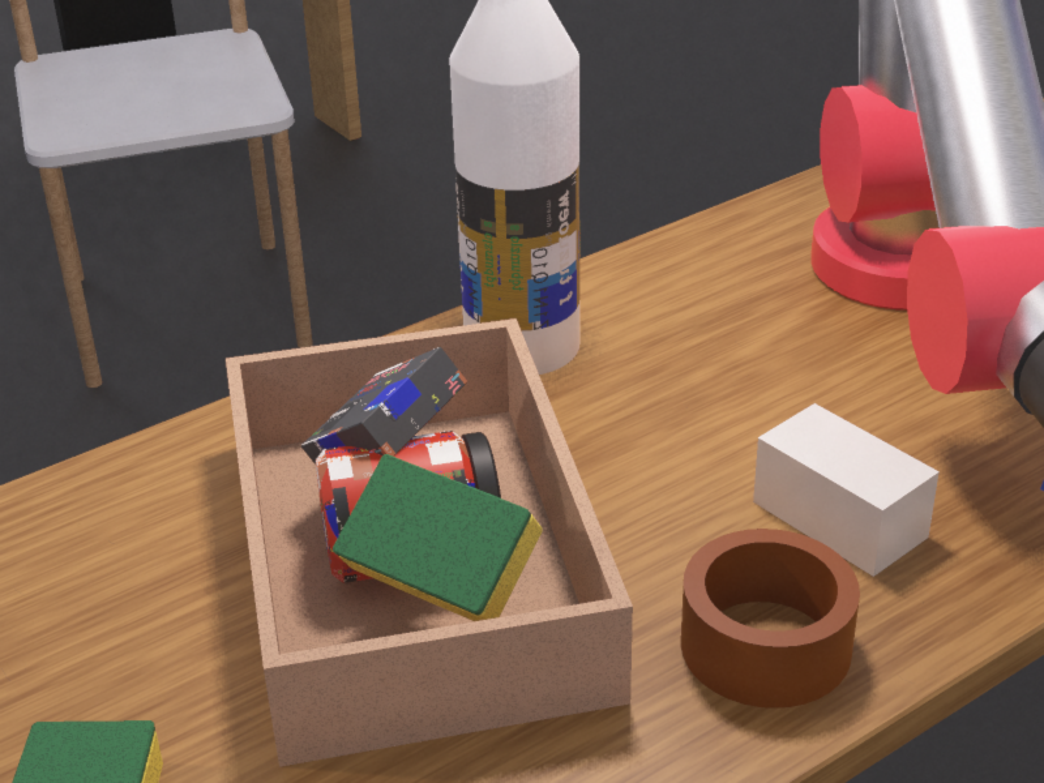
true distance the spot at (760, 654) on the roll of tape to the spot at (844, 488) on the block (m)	0.147
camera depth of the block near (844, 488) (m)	0.985
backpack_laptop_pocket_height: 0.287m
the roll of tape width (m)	0.096
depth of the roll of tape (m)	0.886
